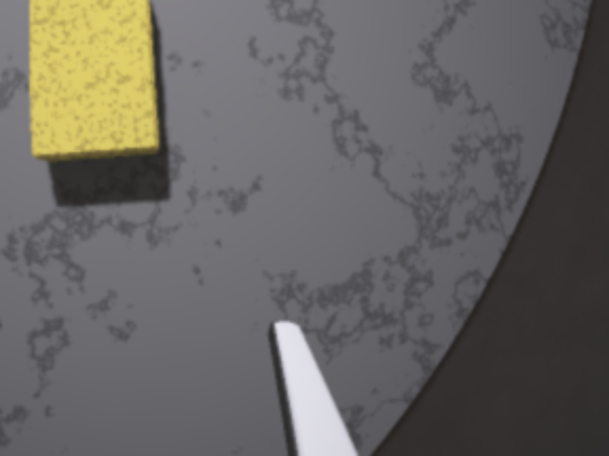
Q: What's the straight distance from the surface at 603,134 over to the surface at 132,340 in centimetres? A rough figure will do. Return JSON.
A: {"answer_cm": 63}
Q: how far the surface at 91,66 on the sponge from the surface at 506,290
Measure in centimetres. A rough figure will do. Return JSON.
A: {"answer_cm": 57}
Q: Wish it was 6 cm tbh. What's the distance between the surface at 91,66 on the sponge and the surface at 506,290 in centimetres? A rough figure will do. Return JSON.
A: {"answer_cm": 57}
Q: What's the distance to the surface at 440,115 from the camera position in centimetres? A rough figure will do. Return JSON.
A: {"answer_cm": 30}
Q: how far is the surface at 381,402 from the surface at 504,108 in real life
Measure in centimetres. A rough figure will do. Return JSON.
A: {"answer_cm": 22}
